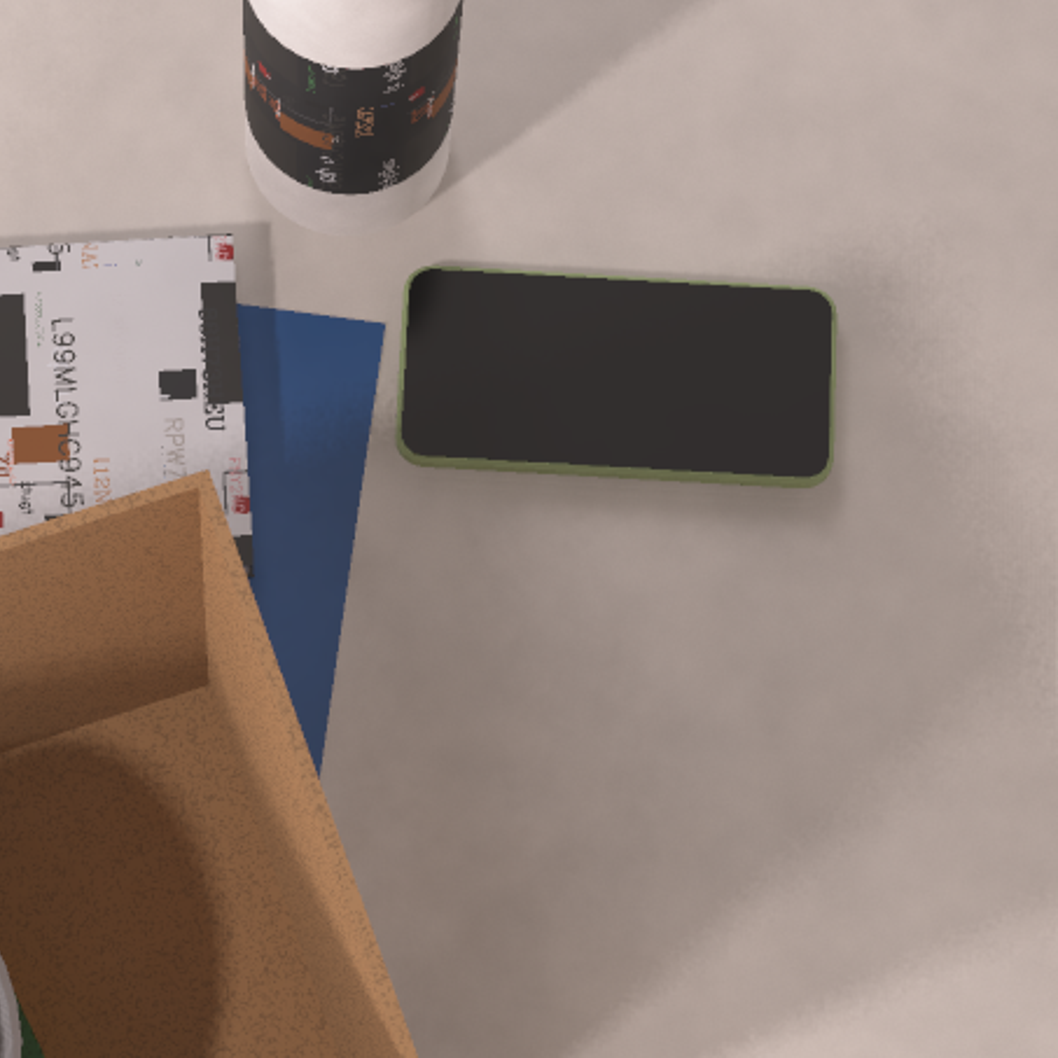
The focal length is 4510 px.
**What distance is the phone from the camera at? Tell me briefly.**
Roughly 1.64 m from the viewpoint.

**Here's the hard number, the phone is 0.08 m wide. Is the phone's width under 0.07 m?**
no

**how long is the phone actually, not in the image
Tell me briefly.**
0.16 m end to end.

